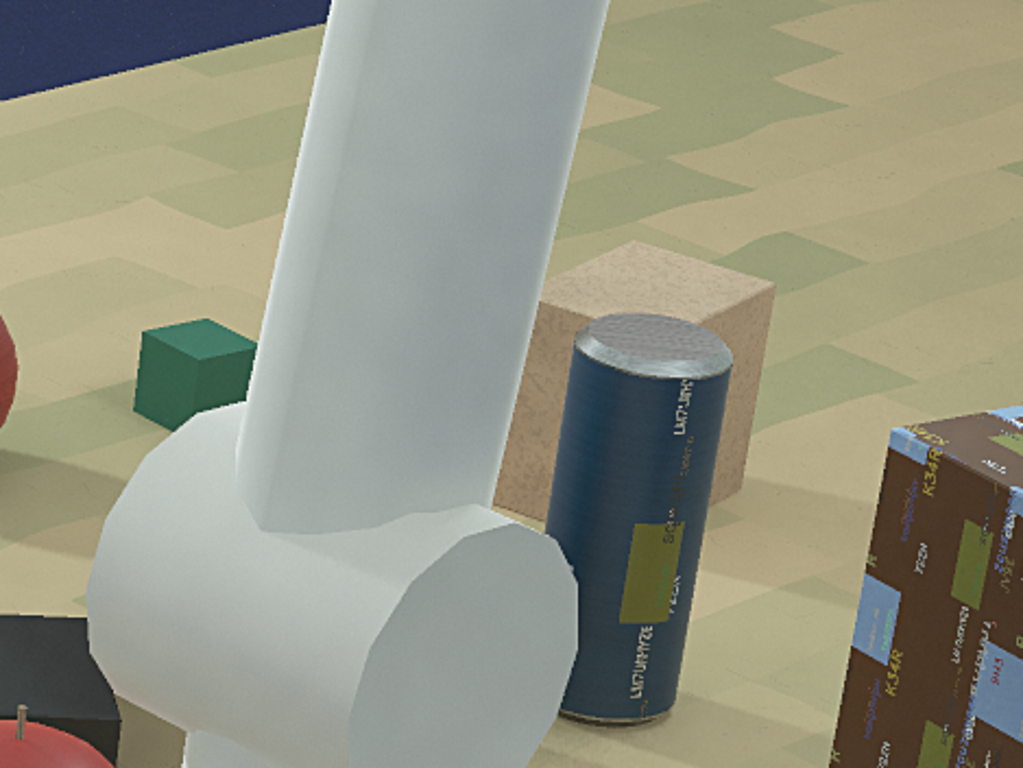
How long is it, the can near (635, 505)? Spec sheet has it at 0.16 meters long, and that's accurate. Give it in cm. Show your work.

Actual span = 16.0 cm (your figure)
So the length is 16.0 cm.
